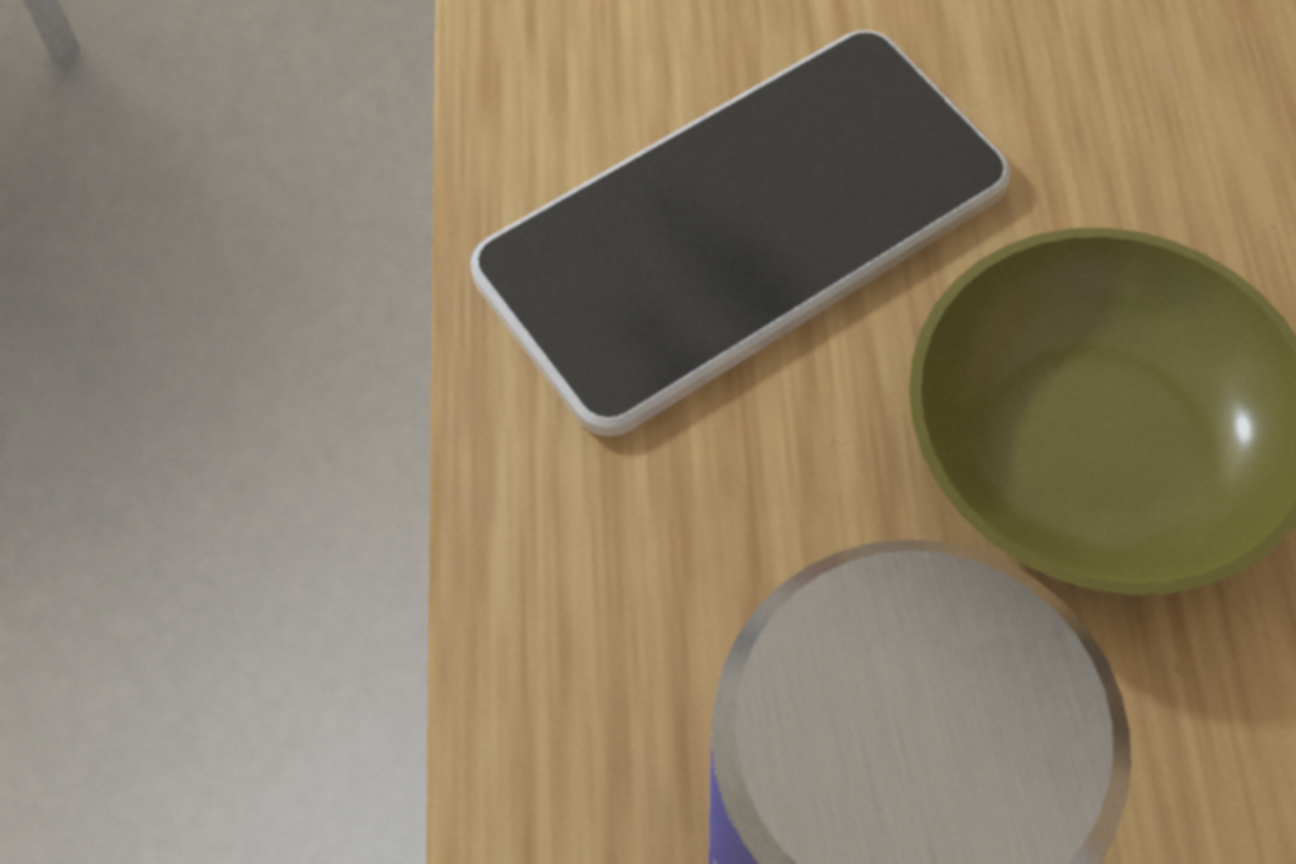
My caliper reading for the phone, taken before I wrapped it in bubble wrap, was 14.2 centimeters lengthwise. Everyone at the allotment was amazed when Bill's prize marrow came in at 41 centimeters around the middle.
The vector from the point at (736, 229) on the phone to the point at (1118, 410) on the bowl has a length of 11.3 centimeters.
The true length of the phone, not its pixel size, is 14.2 centimeters.
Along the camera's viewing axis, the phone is 48.7 centimeters out.
